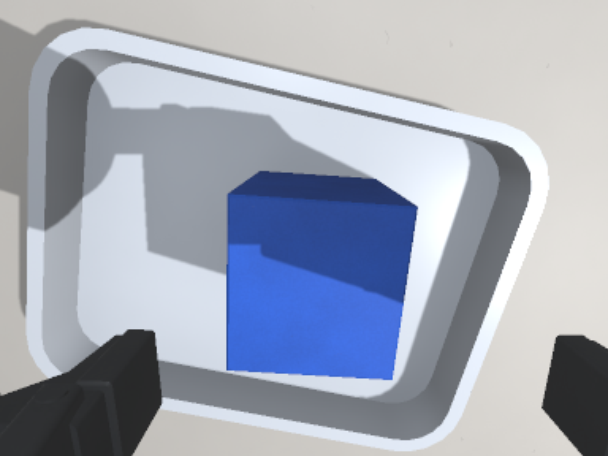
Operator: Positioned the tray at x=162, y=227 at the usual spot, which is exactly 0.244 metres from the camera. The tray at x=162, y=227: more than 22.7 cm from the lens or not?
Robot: yes
